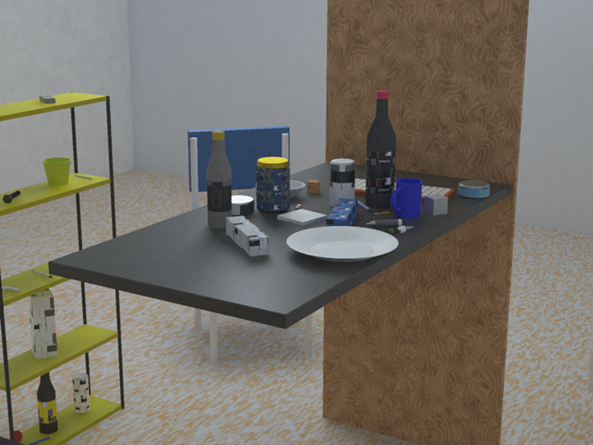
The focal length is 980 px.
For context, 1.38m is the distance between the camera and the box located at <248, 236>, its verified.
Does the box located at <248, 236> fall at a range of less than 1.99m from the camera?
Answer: Yes
